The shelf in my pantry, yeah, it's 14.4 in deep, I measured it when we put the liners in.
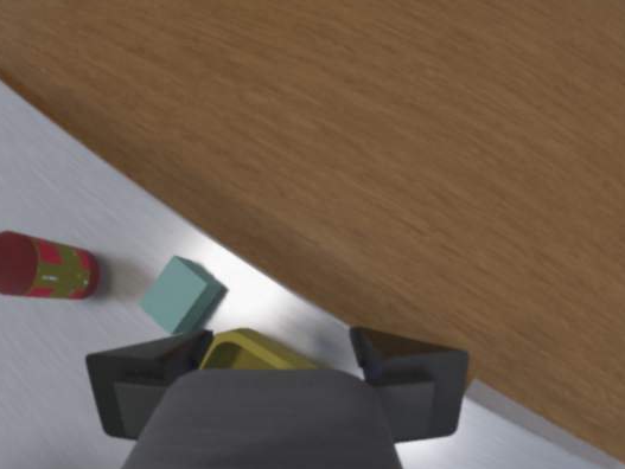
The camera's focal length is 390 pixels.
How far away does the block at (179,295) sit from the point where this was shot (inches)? 10.4 in
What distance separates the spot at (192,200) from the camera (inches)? 44.9 in
